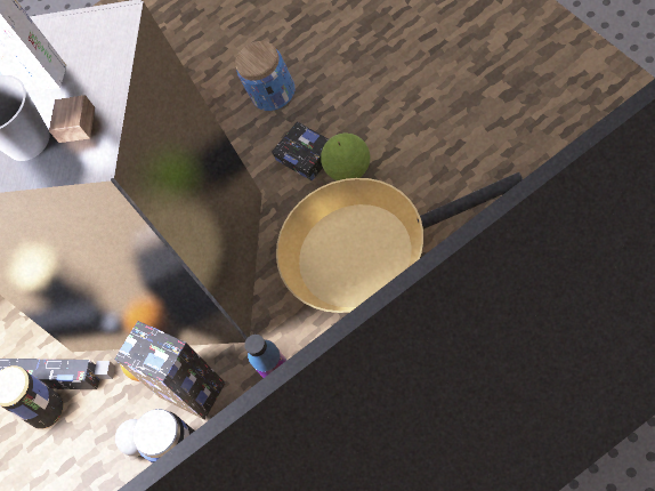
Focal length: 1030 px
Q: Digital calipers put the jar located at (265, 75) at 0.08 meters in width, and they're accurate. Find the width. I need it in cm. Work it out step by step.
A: Actual span = 8.0 cm (your figure)
So the width is 8.0 cm.
